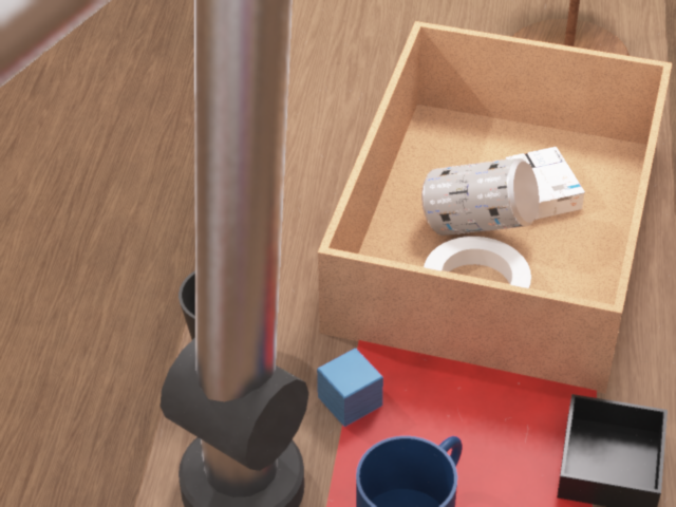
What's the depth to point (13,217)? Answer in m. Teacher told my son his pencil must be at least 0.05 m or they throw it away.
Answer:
2.59
